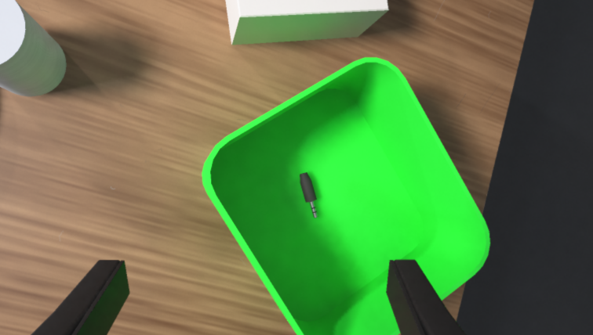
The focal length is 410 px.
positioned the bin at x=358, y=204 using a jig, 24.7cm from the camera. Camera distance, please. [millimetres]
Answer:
247 mm
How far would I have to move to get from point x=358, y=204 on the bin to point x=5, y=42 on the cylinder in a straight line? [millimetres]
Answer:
188 mm
